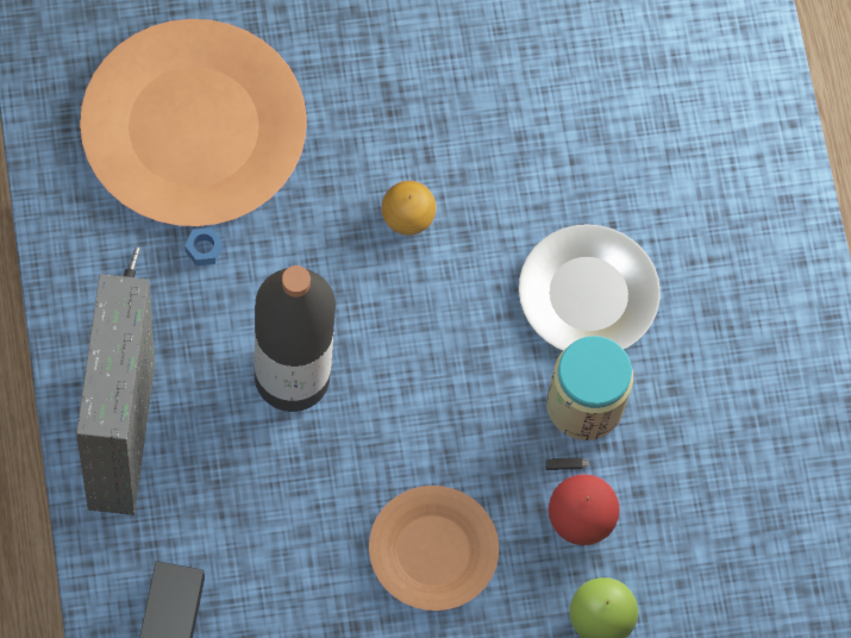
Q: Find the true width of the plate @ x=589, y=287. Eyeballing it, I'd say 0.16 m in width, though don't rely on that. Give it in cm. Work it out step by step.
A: Distance ≈ 380.4 cm
Edge pixels: (519, 289), (658, 284)
Apparent span = √((658 - 519)² + (289 - 284)²) = 139 px
Focal length ≈ 3260 px
Actual span = distance · apparent span / focal length = 380.4 · 139 / 3260 = 16.2 cm
